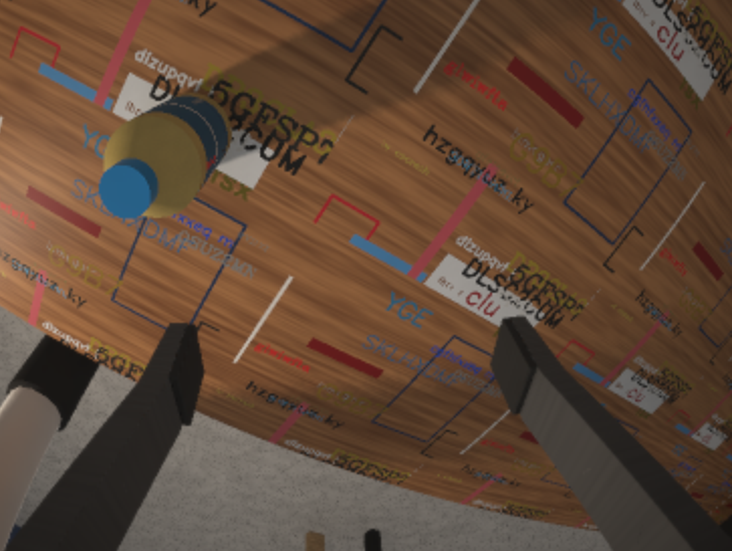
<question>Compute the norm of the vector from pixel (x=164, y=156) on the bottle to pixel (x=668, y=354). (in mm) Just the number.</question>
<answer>596</answer>
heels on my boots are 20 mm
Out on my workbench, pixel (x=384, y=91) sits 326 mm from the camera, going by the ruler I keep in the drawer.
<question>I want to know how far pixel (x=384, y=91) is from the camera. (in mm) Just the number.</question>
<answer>326</answer>
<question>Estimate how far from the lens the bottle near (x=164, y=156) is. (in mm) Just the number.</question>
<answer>226</answer>
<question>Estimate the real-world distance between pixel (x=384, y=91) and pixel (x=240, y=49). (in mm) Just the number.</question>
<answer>112</answer>
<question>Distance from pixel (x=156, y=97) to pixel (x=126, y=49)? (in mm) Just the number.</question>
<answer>47</answer>
